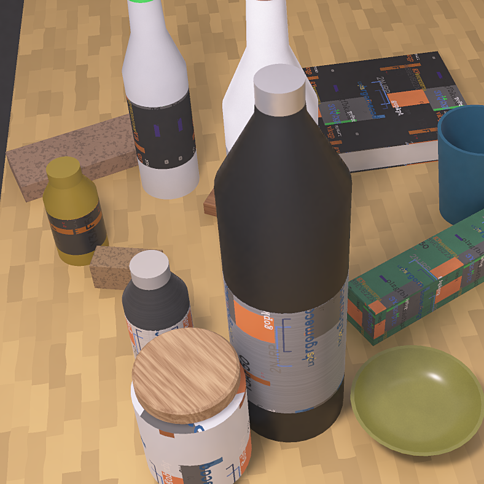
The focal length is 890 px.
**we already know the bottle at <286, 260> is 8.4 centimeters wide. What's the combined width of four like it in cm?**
33.6

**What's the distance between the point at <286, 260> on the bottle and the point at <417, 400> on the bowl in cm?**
22.9

